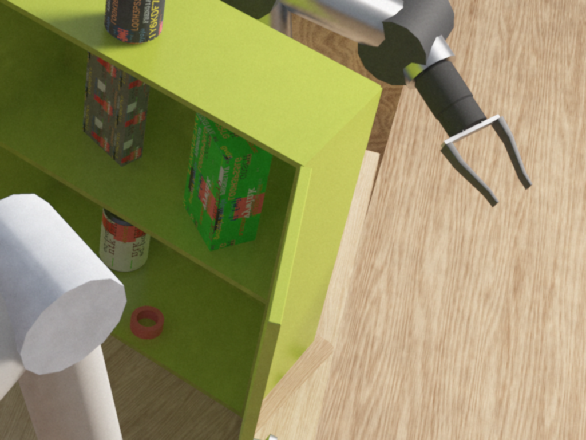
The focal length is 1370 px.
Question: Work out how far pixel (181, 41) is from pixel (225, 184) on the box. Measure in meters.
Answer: The distance from pixel (225, 184) on the box to pixel (181, 41) is 0.19 m.

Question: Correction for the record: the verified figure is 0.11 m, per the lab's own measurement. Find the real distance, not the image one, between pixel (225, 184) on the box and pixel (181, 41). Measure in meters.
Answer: From pixel (225, 184) on the box to pixel (181, 41) it is 0.11 m.

